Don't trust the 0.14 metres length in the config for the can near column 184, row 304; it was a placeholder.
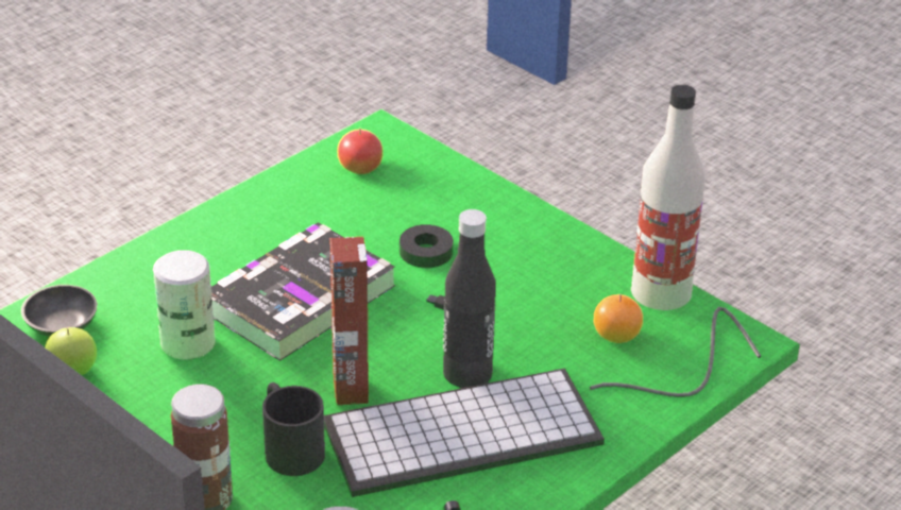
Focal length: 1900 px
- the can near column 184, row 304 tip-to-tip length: 0.13 metres.
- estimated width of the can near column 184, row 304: 0.06 metres.
